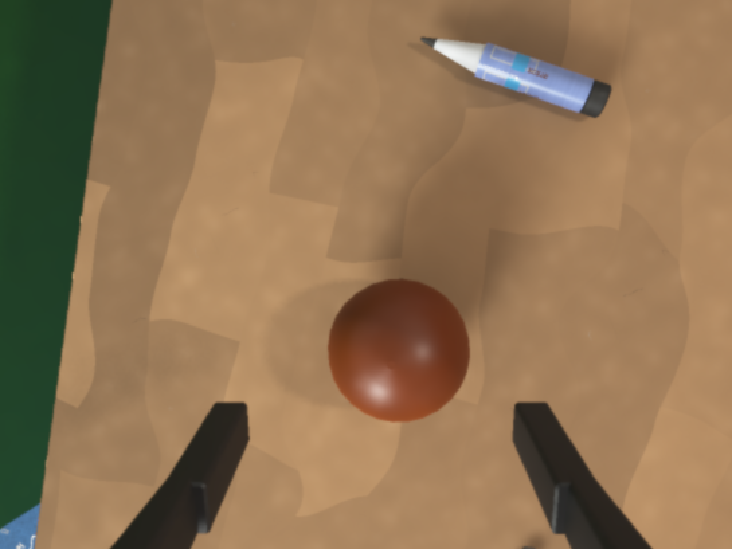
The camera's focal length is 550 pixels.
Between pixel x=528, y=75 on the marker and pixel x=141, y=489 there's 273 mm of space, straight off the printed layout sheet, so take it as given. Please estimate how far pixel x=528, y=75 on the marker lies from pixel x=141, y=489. 273 mm
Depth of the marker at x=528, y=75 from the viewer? 231 mm
